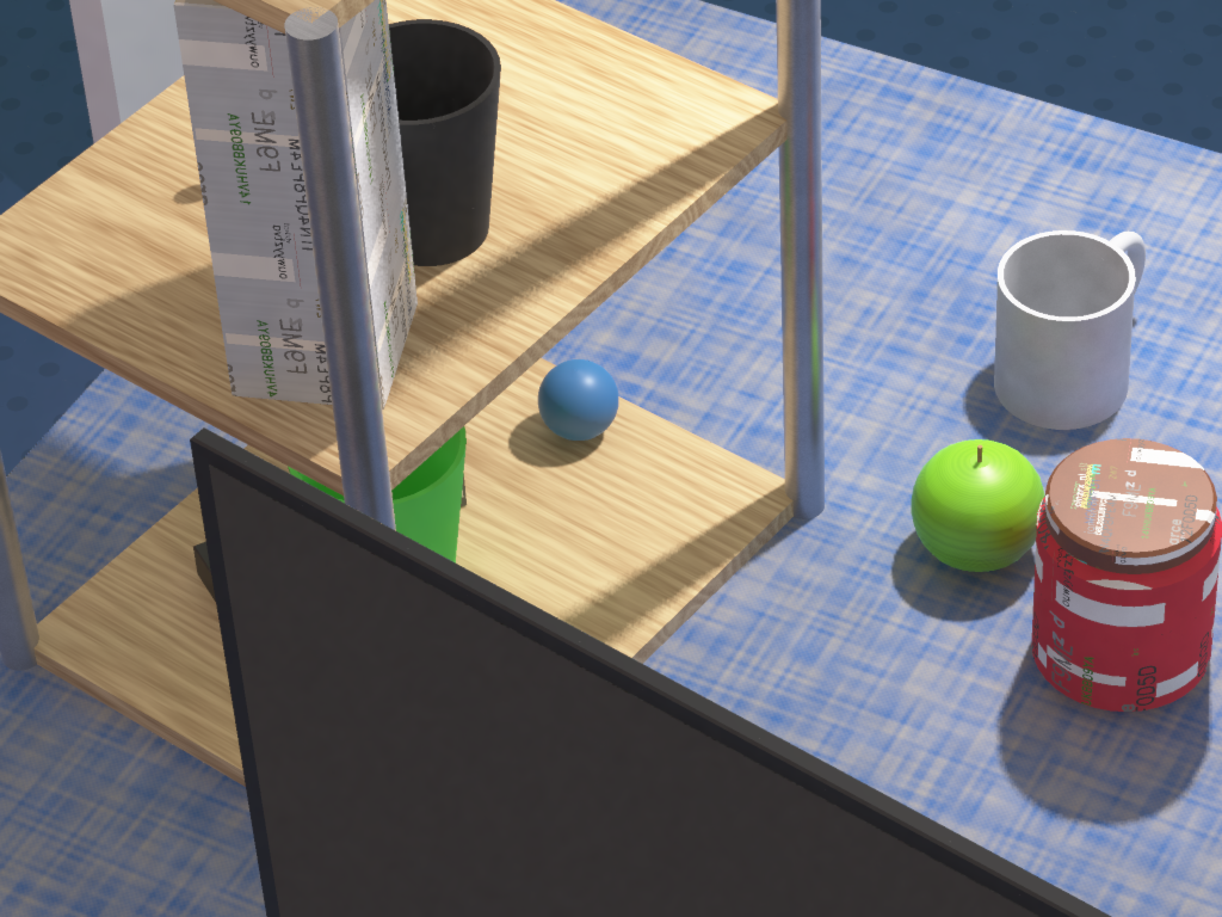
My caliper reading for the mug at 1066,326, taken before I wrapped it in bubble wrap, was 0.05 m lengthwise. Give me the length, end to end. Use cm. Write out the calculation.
Actual size ≈ 5.0 cm (from the question)
So the length is 5.0 cm.
